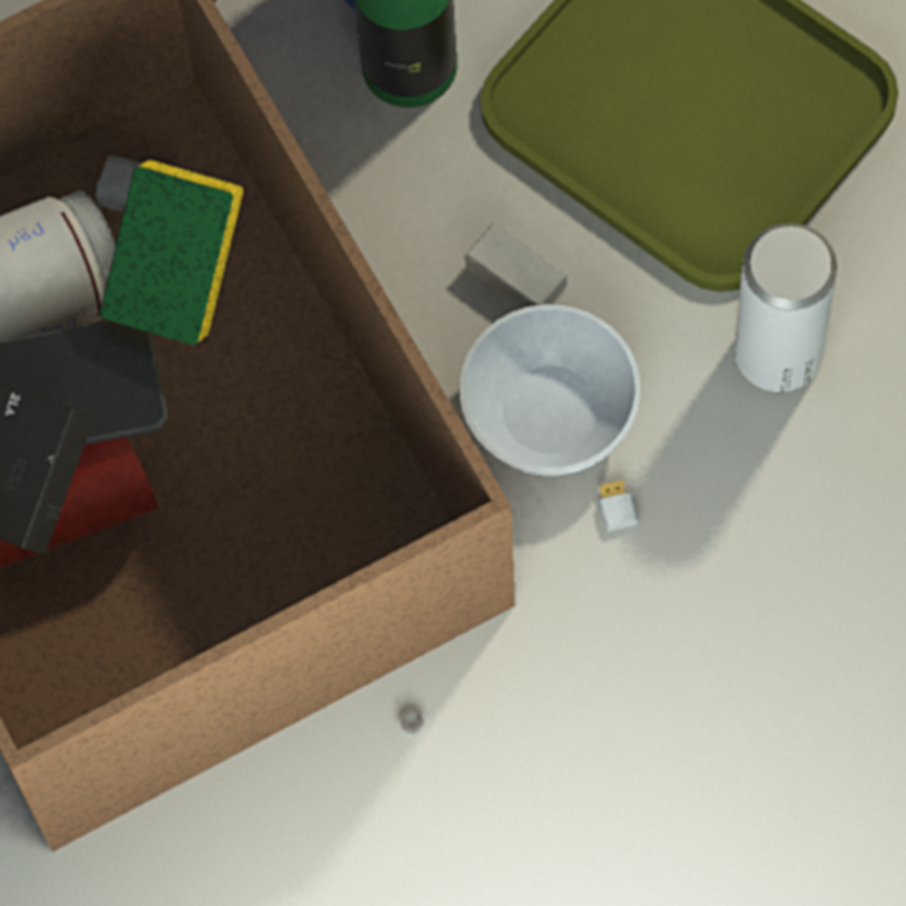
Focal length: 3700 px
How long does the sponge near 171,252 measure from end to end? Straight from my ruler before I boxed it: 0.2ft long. 0.2ft
